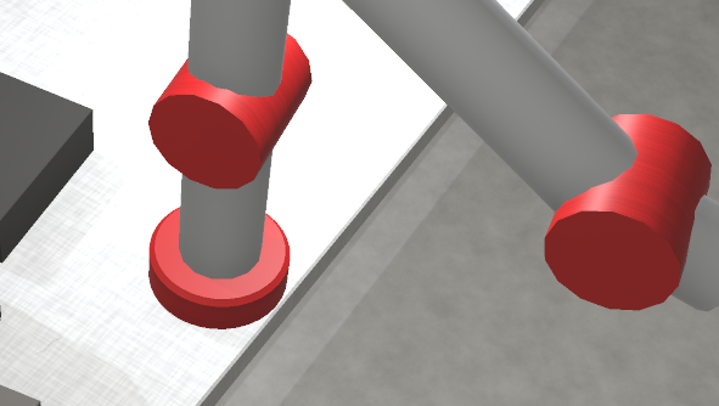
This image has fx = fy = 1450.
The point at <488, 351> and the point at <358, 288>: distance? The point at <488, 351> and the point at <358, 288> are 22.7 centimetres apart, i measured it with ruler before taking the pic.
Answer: 22.7 centimetres.
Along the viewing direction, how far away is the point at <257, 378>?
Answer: About 214.3 centimetres.
